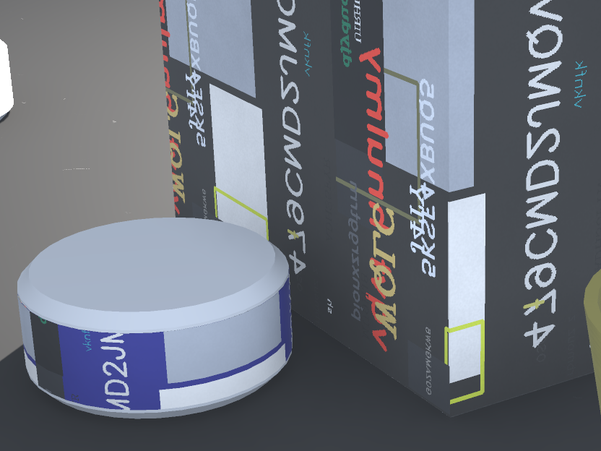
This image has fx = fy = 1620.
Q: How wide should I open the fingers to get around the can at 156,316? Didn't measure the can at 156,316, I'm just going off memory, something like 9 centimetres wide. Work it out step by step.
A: Distance: about 49.7 cm
Edges: (22, 330), (290, 305)
Span in pixels = sqrt((290 - 22)^2 + (330 - 305)^2) = 269 px
Actual span = distance * span in pixels / focal length = 49.7 * 269 / 1620 = 8.3 cm
